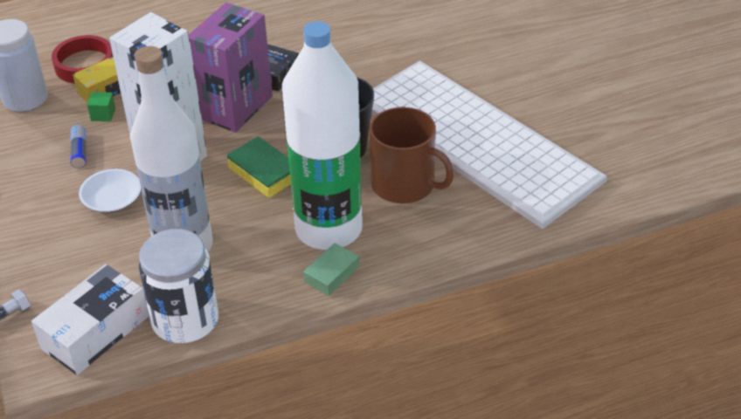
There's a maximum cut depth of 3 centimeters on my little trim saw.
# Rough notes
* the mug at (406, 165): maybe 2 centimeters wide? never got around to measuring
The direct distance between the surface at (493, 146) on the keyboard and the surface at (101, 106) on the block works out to 56 centimeters.
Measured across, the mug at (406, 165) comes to 9 centimeters.
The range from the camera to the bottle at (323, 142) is 135 centimeters.
